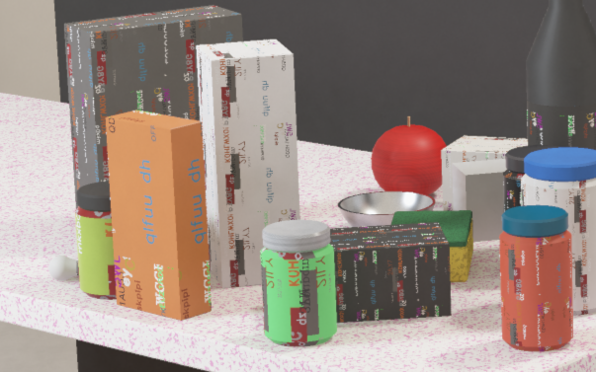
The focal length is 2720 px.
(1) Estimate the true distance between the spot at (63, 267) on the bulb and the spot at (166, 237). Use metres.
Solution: 0.18 metres
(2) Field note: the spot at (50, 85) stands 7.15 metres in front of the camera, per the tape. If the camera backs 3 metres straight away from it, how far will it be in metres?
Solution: 10.15 metres
